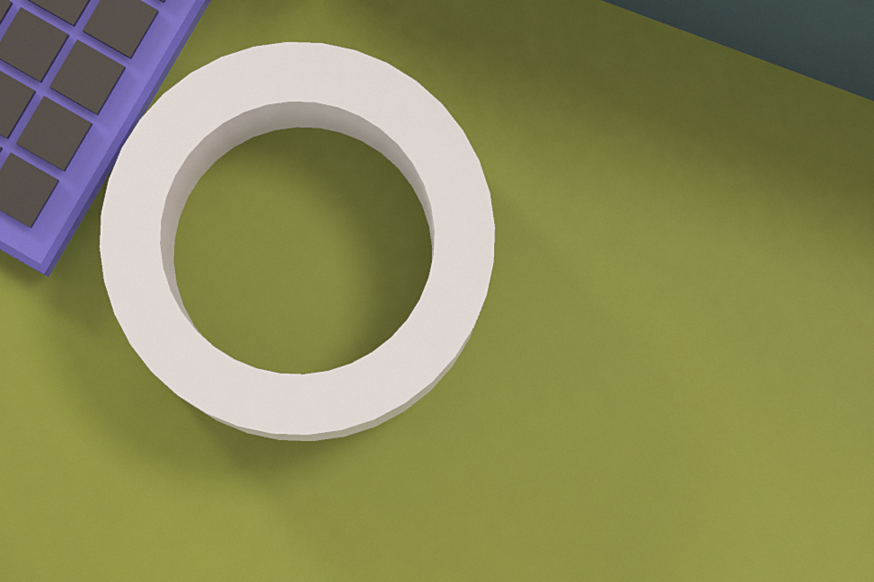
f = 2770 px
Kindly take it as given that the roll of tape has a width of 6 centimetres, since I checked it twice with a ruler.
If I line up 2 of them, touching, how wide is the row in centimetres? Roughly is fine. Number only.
12
